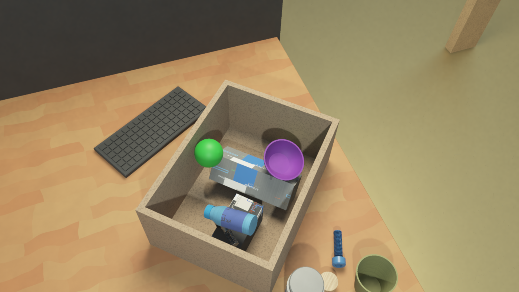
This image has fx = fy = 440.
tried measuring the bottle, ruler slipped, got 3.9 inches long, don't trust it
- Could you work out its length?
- approx. 4.5 inches
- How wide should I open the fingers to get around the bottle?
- approx. 1.6 inches
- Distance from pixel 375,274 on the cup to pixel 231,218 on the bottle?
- approx. 13.9 inches
